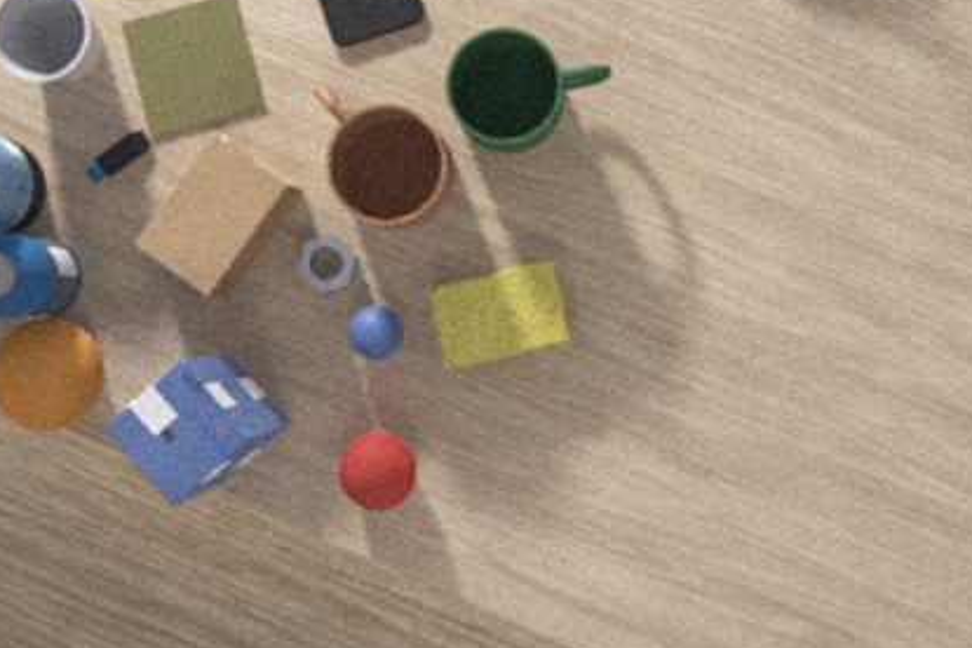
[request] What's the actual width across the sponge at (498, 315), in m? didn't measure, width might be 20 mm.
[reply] 0.06 m.
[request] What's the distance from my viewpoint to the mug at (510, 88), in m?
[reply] 1.57 m.
